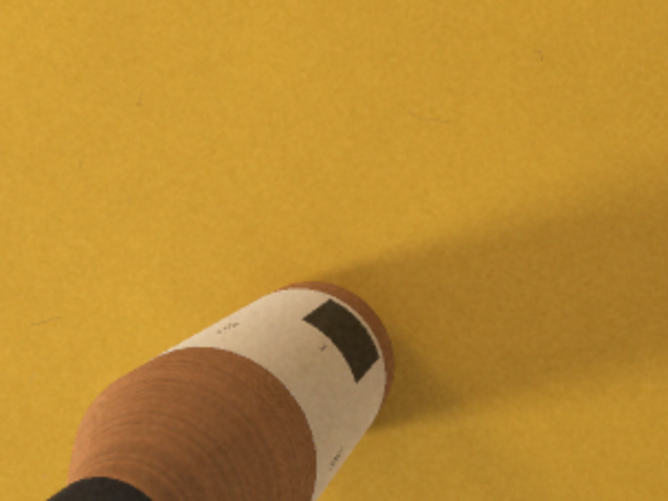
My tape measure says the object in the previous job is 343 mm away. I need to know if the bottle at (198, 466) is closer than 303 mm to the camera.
Yes

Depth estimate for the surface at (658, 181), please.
293 mm

